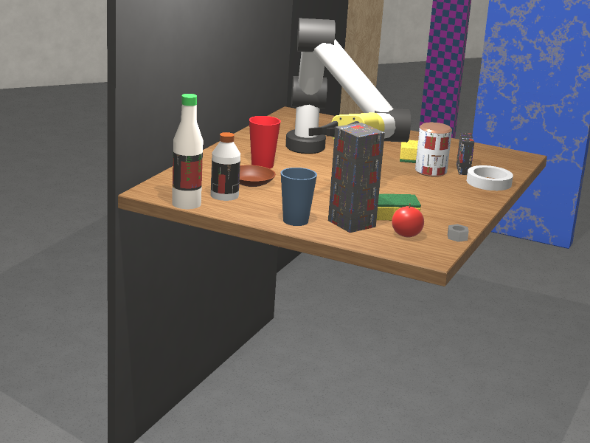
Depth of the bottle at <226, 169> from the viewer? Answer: 7.6 ft
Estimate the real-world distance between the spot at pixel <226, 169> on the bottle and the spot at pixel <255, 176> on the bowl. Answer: 0.6 ft
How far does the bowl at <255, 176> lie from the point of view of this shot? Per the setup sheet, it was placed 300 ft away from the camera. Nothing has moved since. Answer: I think there's been a mix-up: it looks like 8.2 ft, not 300 ft.
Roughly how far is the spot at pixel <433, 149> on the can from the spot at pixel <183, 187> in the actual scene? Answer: 2 ft
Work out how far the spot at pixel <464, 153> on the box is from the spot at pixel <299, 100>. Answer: 1.3 ft
